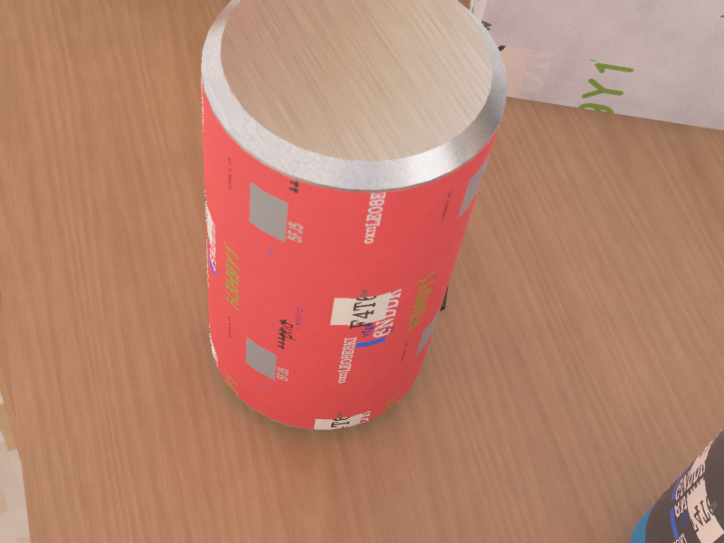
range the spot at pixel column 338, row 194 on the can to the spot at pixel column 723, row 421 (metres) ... 0.17
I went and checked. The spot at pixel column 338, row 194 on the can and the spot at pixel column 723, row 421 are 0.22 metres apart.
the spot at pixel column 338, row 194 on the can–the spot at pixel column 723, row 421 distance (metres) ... 0.22
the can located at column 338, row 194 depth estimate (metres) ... 0.27
